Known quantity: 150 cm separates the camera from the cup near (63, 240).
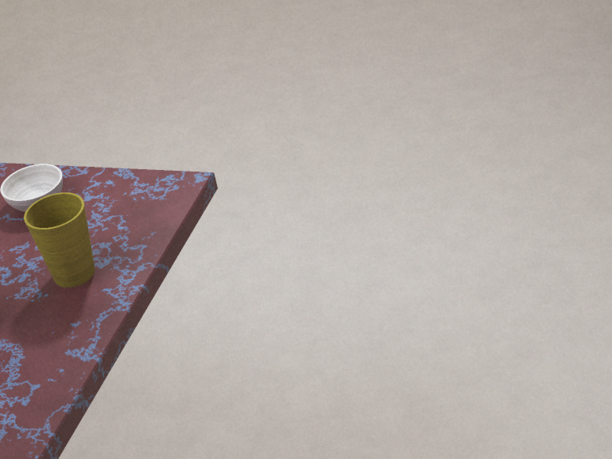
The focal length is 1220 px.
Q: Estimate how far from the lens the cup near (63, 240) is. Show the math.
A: Distance ≈ 150.0 cm (as stated)
So the depth is 150.0 cm.
